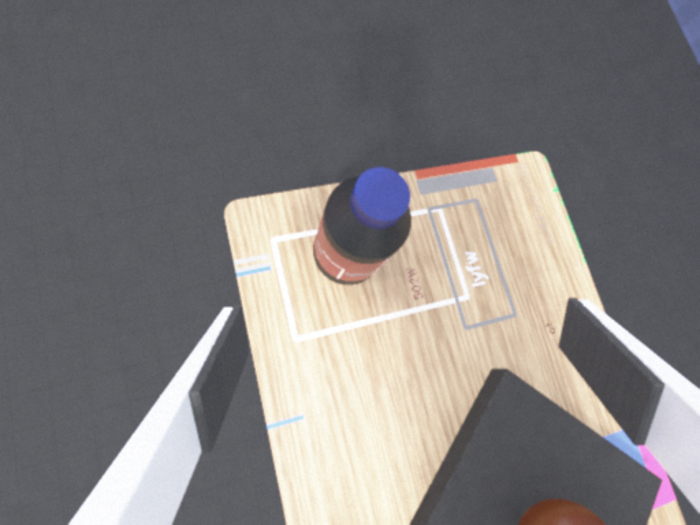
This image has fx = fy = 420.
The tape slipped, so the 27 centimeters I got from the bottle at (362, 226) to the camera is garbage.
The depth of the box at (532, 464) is 28 centimeters.
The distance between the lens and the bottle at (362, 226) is 23 centimeters.
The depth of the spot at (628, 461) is 30 centimeters.
